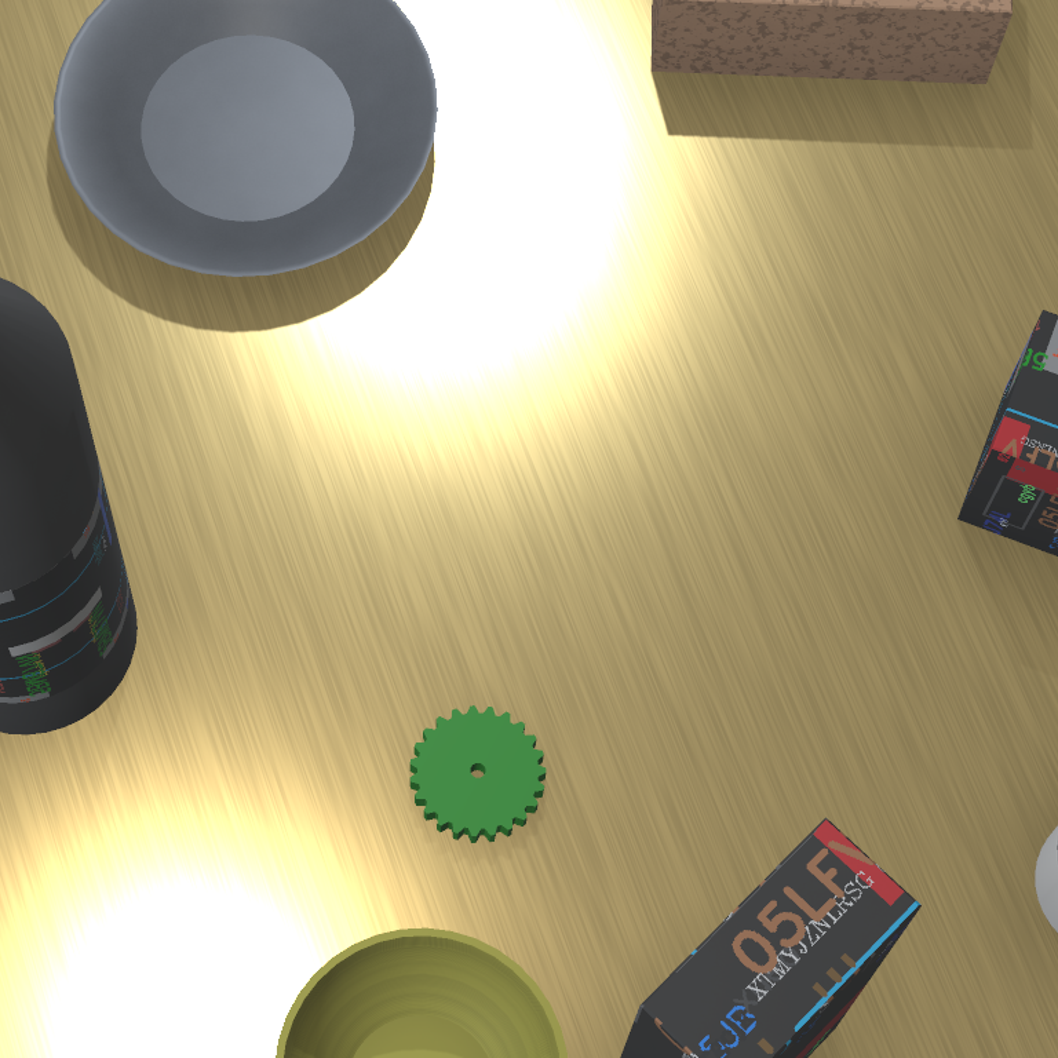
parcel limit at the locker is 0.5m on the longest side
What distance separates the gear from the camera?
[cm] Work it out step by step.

Physical size: about 5.1 cm
Opposite edges: (413, 774), (544, 774)
Size in the image = 544 - 413 = 131 px
Focal length: about 2770 px
Depth = focal length * physical size / size in the image = 2770 * 5.1 / 131 = 107.8 cm
